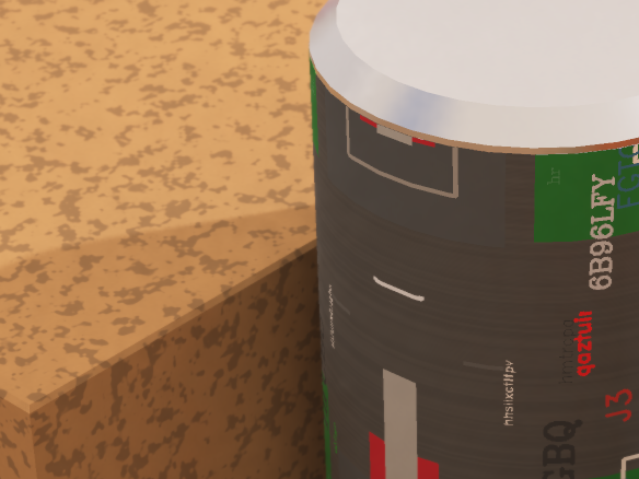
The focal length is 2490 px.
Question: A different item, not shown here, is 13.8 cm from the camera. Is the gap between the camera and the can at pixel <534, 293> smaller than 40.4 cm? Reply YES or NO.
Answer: YES

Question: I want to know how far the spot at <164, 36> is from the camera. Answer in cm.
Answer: 45.9 cm

